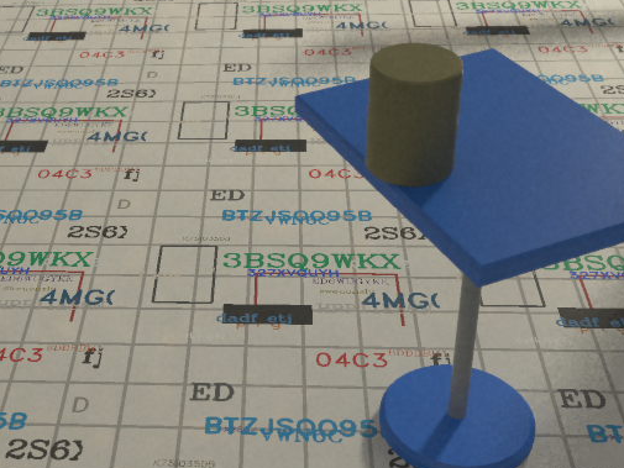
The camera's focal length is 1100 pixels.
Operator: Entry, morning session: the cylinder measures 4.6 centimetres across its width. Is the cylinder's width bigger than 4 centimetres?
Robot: Yes.
